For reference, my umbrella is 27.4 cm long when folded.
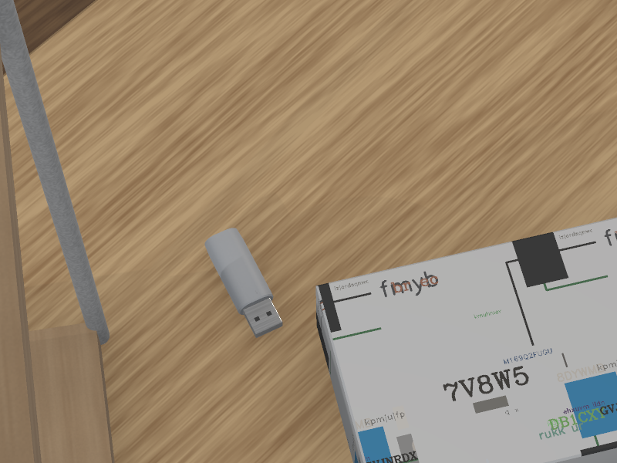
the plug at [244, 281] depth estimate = 71.3 cm
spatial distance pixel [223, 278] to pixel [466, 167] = 11.5 cm
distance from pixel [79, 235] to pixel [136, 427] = 10.3 cm
